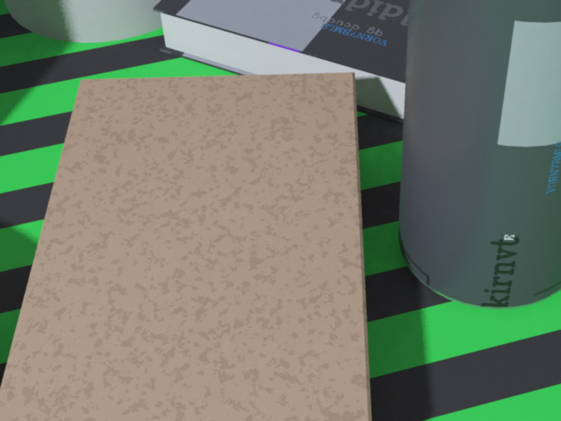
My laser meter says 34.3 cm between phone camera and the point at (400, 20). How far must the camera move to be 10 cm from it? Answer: 24.3 cm
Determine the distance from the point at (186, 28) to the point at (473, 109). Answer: About 15.8 cm
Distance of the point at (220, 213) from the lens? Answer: About 26.4 cm
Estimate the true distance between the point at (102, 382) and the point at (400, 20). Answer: About 17.6 cm
